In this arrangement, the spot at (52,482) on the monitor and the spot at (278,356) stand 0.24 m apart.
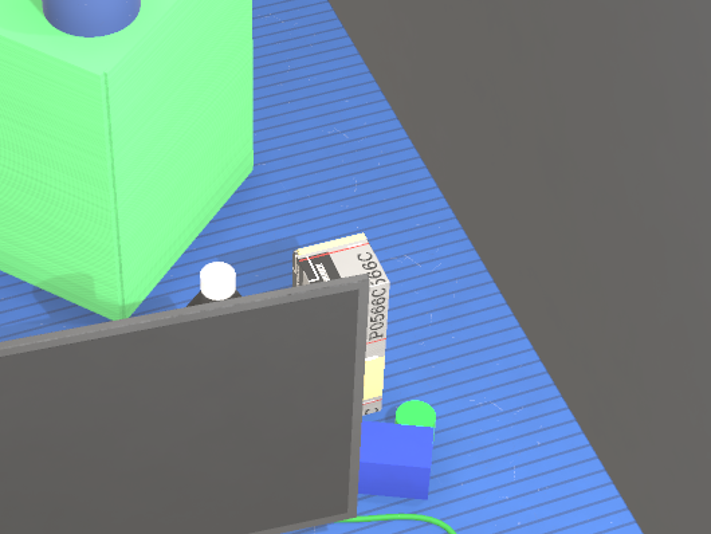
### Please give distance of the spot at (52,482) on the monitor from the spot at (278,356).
0.24 m

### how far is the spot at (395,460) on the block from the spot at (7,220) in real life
0.52 m

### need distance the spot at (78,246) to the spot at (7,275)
0.14 m

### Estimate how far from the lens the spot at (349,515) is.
2.05 m

